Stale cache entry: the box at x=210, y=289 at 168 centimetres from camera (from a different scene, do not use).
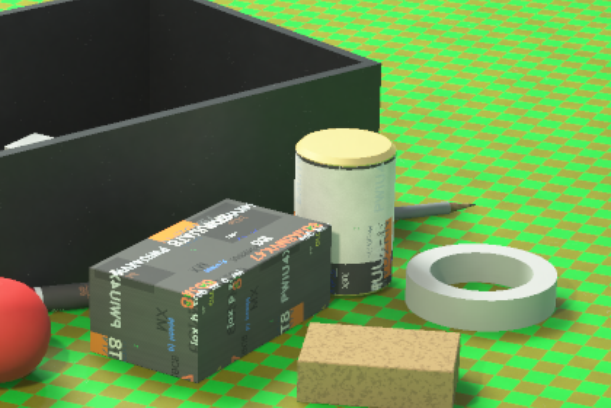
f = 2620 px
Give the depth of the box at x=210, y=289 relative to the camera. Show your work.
Actual size ≈ 19.8 cm
Edges: (92, 350), (330, 231)
Size in the image = sqrt((330 - 92)^2 + (350 - 231)^2) = 266 px
Depth = focal length * actual size / size in the image = 2620 * 19.8 / 266 = 195.0 cm
